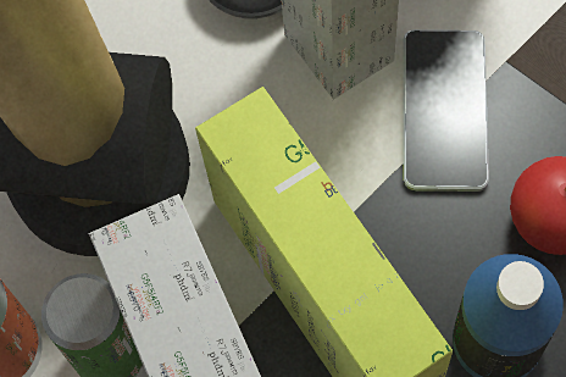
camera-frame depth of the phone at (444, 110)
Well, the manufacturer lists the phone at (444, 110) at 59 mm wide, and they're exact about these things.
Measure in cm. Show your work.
Physical size ≈ 5.9 cm (as stated)
Edges: (403, 111), (485, 109)
Apparent size = √((485 - 403)² + (111 - 109)²) = 82 px
Focal length ≈ 1370 px
Distance from the camera = focal length · physical size / apparent size = 1370 · 5.9 / 82 = 98.6 cm
